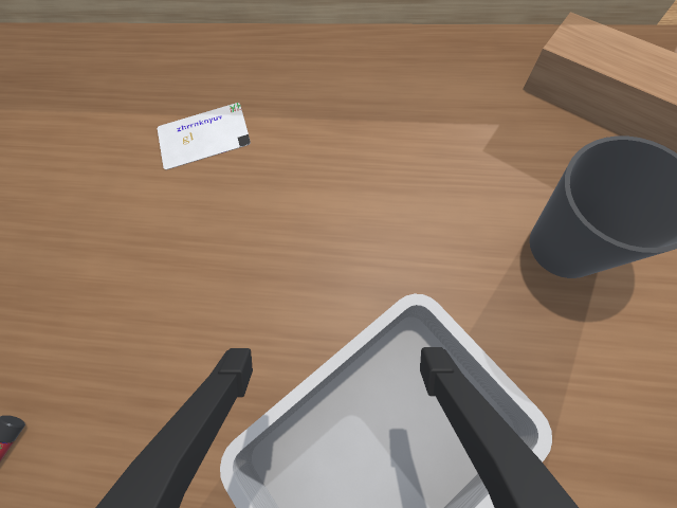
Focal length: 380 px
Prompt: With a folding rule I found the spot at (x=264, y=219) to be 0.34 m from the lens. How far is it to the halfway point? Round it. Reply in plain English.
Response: Going by the figure you gave, it's 0.17 m.

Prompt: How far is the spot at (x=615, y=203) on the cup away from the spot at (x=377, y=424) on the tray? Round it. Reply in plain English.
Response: 0.24 m

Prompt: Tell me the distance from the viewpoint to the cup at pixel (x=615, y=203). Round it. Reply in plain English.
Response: 0.28 m.

